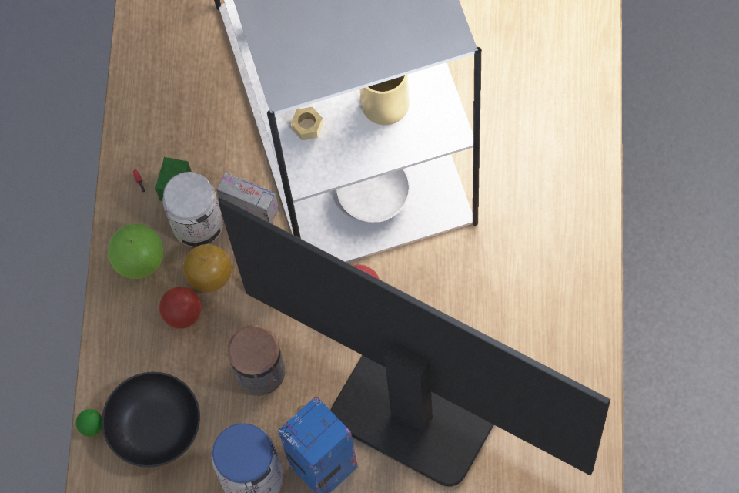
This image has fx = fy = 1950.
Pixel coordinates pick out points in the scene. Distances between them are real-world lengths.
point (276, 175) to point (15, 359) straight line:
1.01 metres
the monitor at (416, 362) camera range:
2.58 metres
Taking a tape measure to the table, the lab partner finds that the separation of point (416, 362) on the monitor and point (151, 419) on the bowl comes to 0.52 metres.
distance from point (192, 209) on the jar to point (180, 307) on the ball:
0.16 metres
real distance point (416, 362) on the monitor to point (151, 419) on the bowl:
0.52 metres
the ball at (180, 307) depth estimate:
3.09 metres
